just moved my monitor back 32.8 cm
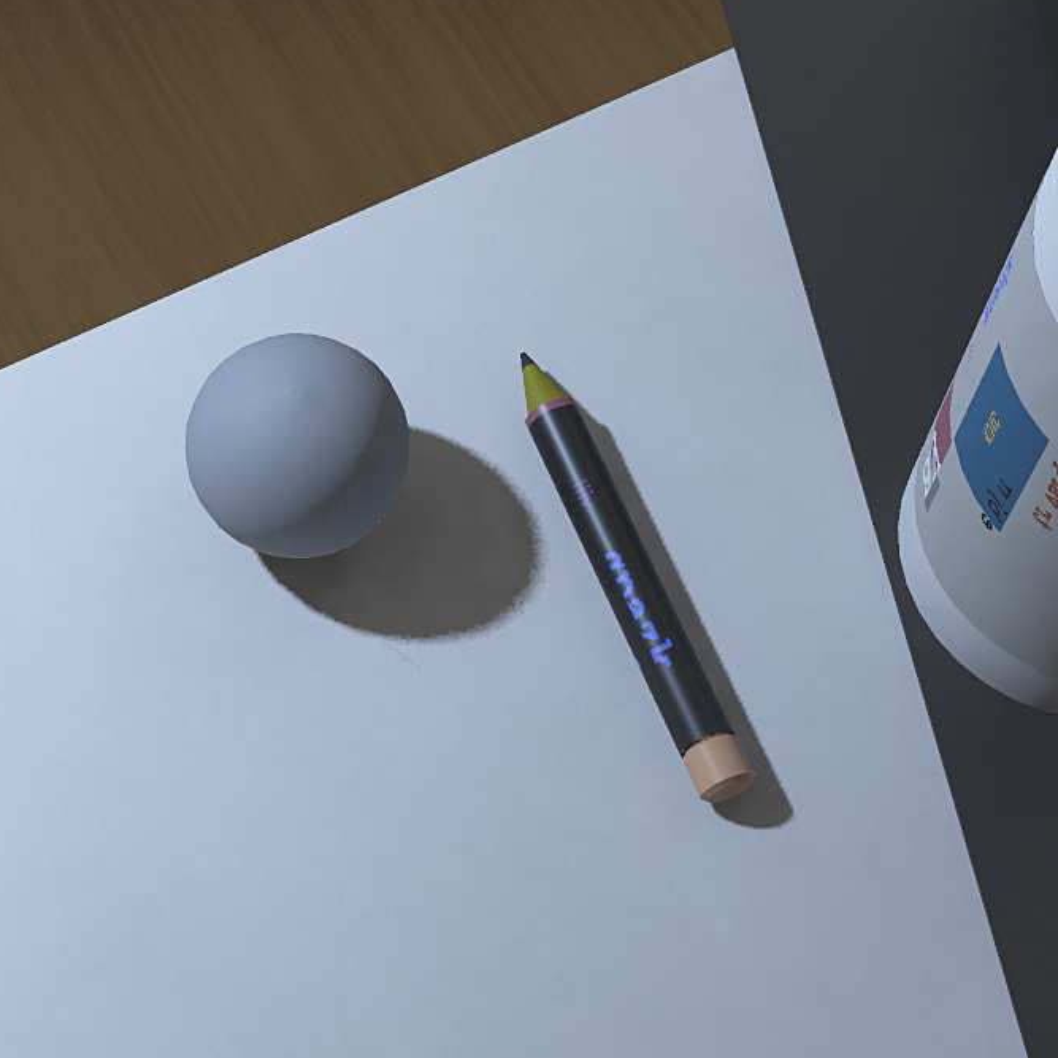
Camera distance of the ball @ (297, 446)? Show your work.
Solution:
Real size ≈ 3.9 cm
Edge pixels: (186, 445), (408, 445)
Size in the image = 408 - 186 = 222 px
Focal length ≈ 2680 px
Depth = focal length × real size / size in the image = 2680 × 3.9 / 222 = 47.1 cm
